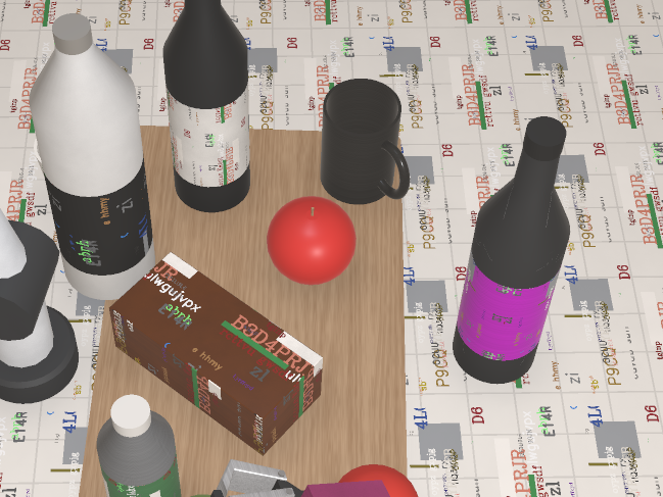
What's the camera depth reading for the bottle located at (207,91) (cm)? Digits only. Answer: 121.7
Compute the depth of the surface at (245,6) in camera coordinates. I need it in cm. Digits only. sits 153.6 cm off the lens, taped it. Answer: 153.6
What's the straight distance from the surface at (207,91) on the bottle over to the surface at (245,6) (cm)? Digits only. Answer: 34.5
